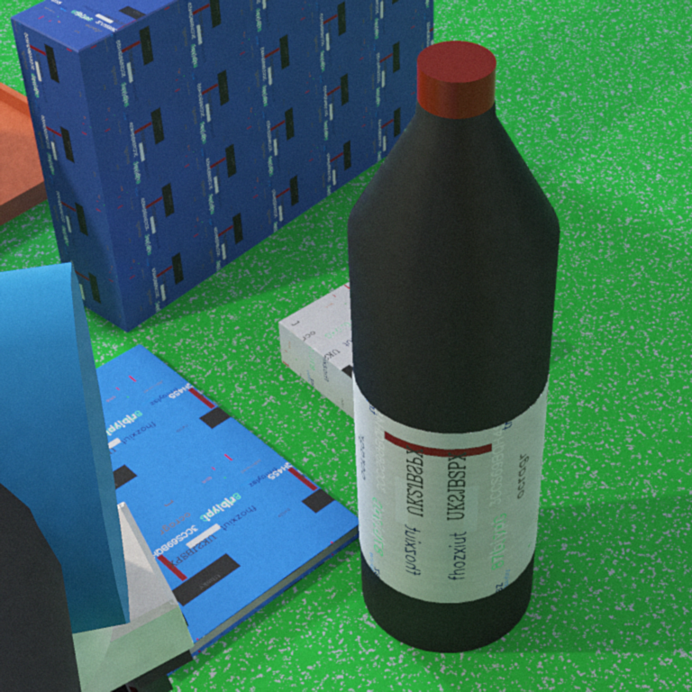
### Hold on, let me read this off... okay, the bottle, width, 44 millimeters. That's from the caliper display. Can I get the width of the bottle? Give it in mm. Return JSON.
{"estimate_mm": 44}

